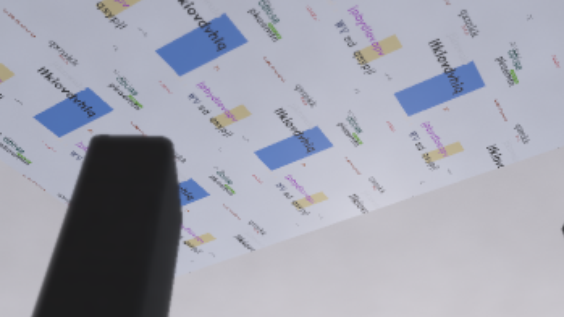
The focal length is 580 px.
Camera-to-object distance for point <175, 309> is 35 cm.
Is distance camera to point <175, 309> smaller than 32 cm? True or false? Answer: false
